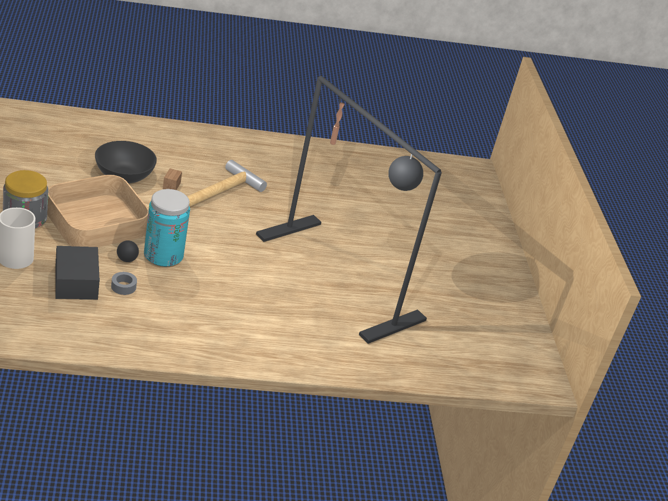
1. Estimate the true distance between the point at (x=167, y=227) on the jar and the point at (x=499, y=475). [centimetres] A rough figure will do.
99
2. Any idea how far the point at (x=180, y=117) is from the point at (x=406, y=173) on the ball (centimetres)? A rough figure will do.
232
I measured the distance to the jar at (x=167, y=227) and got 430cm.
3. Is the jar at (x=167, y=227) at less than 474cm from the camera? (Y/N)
Y.
